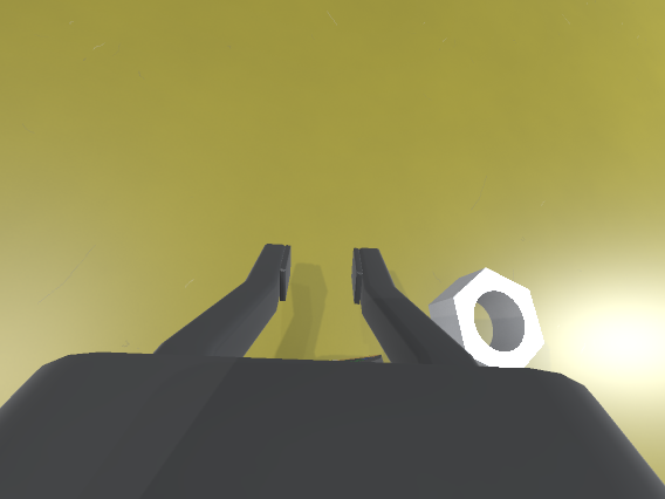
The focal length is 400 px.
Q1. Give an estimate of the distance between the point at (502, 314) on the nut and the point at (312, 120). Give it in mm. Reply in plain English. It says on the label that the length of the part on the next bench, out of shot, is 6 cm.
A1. Just about 127 mm.

